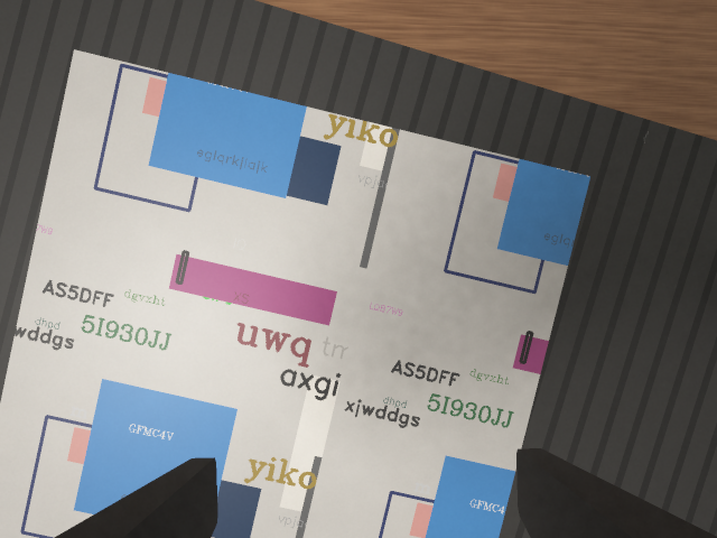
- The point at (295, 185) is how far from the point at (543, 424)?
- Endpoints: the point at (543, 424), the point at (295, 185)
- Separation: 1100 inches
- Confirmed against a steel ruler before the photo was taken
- Roughly 5.5 inches. The 1100 inches figure must have the wrong number or unit.
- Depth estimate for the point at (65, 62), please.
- 8.2 inches
